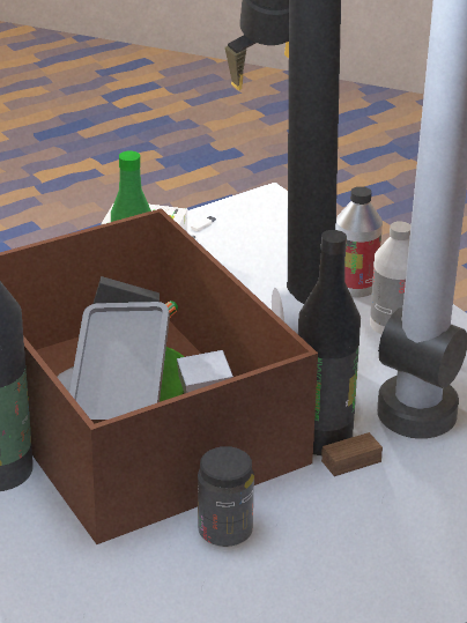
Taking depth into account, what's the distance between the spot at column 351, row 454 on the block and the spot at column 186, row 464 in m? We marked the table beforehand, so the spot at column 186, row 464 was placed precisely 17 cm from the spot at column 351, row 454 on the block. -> 0.17 m
